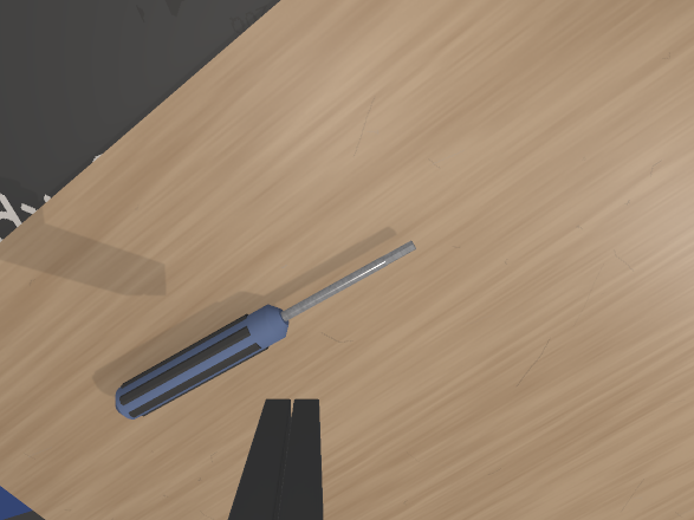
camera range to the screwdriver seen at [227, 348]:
161 mm
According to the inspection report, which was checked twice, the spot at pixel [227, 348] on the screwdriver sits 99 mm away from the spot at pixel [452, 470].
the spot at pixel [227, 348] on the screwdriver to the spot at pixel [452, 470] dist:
99 mm
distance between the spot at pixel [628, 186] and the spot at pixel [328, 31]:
99 mm
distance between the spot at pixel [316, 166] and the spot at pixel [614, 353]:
120 mm
